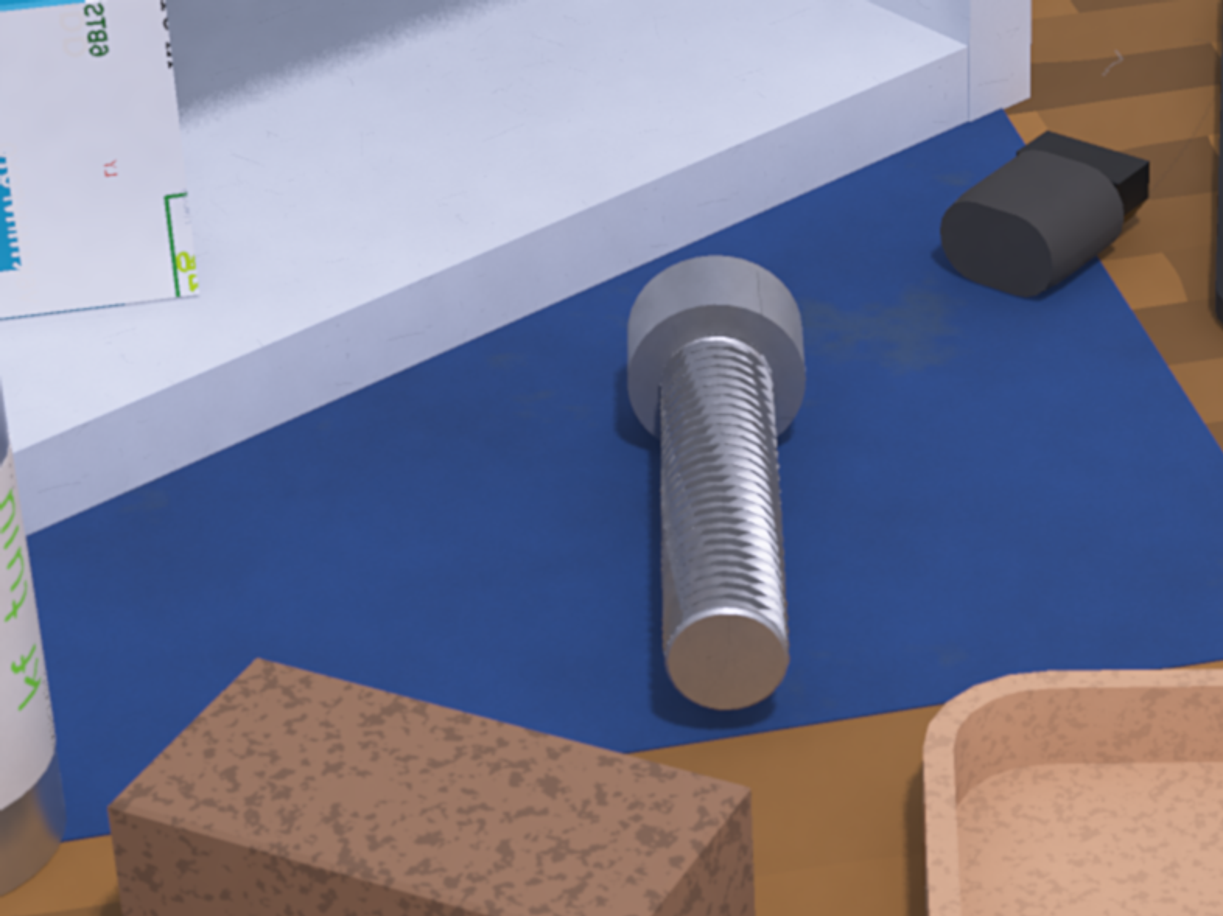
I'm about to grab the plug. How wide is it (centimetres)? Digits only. 2.5
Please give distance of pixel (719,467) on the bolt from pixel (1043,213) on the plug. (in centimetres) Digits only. 11.6
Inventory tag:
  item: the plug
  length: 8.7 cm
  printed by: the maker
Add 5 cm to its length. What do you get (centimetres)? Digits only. 13.7
